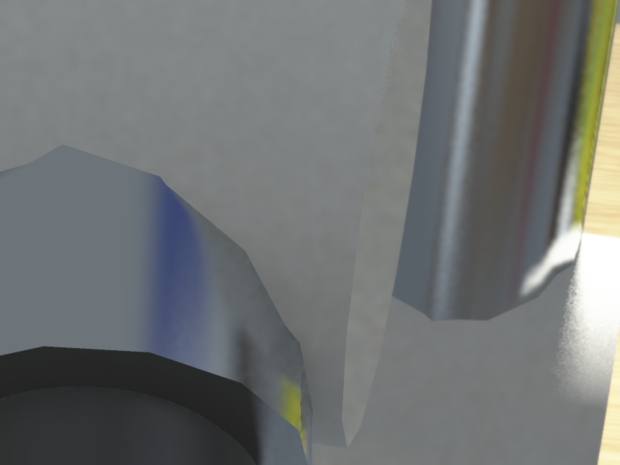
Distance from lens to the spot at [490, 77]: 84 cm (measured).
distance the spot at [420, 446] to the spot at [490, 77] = 15 cm.
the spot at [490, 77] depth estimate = 84 cm.
